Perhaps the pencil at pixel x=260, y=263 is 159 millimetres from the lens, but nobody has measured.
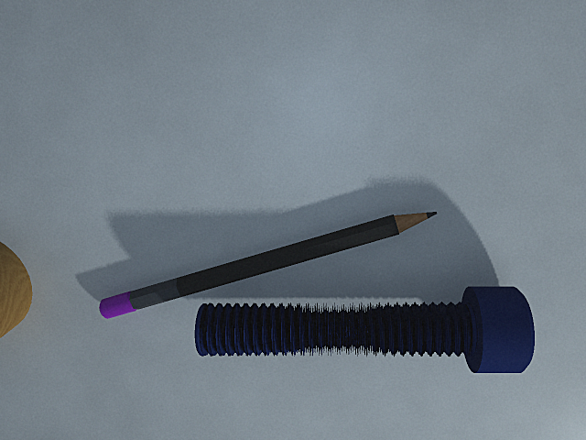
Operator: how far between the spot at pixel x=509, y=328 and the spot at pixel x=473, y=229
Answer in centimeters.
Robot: 3.9 cm
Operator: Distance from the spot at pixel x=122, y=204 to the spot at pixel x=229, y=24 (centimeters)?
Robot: 7.8 cm
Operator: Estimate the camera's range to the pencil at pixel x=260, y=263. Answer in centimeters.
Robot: 18.7 cm
